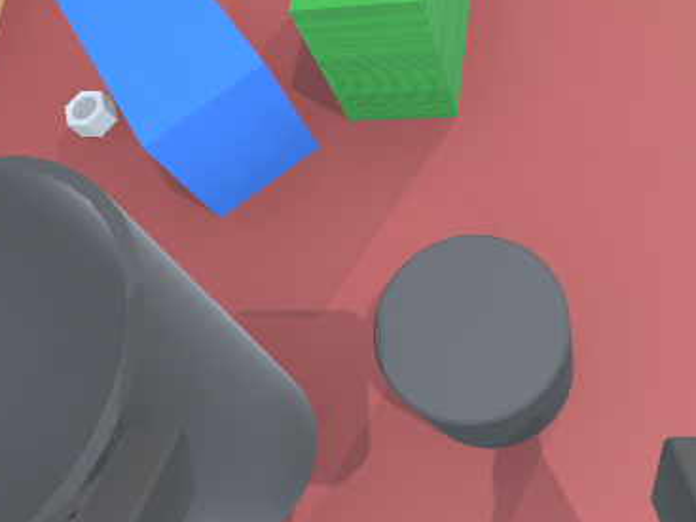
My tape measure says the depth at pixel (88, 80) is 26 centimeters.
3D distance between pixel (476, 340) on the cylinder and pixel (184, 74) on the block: 10.8 centimeters
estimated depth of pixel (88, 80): 26 centimeters
